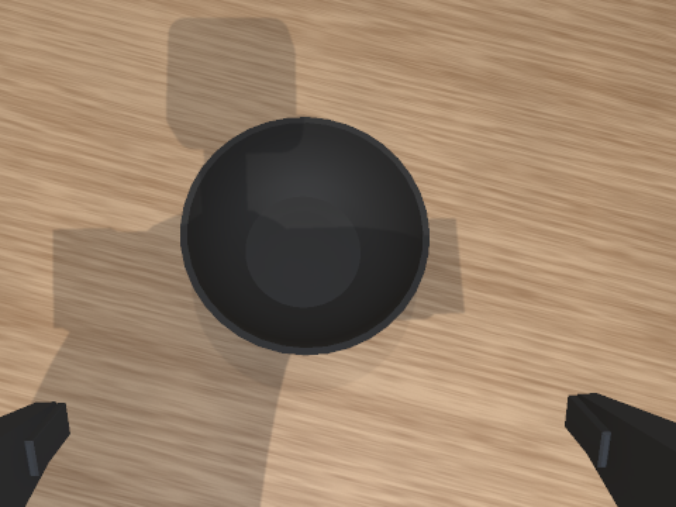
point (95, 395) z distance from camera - 24 centimetres
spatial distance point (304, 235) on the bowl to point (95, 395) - 12 centimetres
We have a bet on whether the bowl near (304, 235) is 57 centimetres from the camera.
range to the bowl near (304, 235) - 26 centimetres
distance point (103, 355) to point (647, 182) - 30 centimetres
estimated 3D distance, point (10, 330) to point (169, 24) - 18 centimetres
